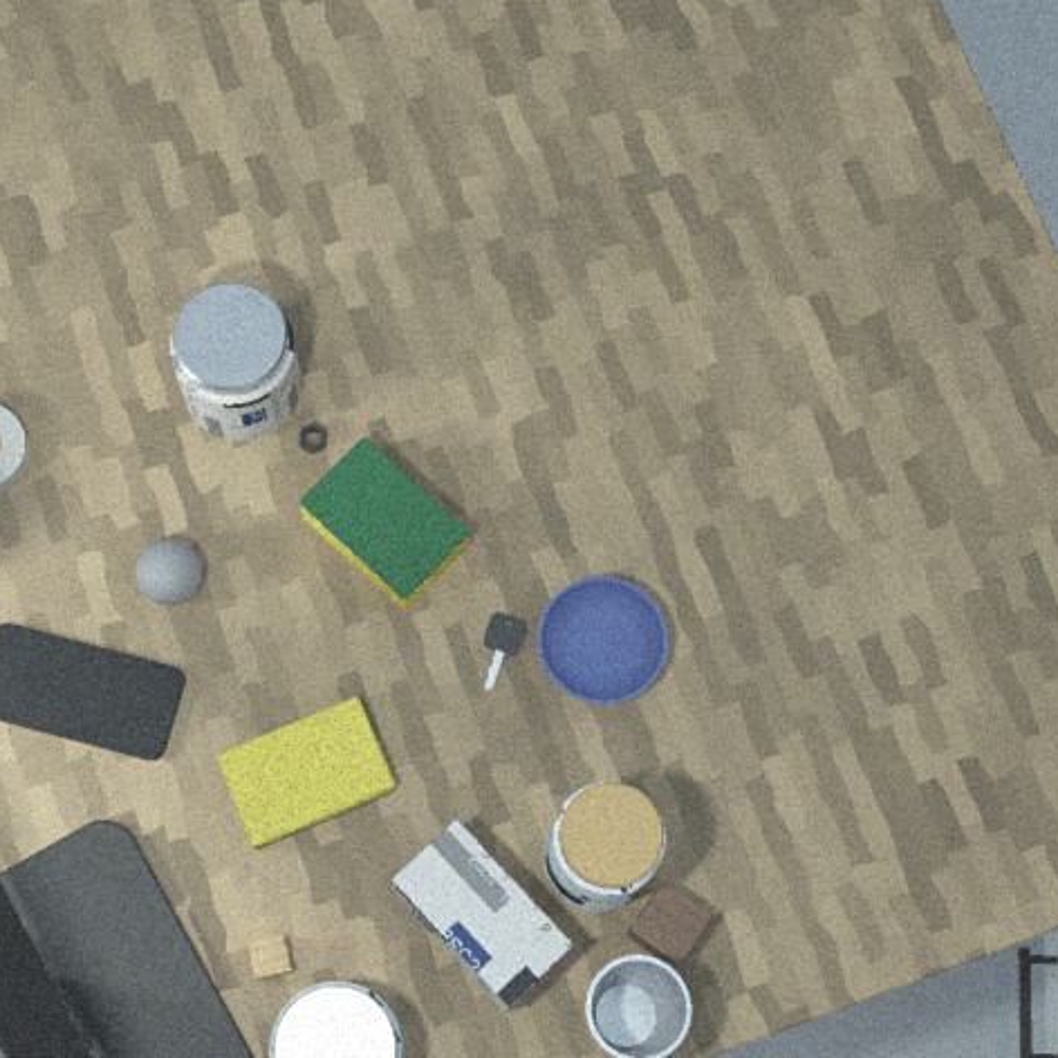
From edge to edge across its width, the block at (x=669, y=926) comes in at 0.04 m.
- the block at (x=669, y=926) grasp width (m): 0.04
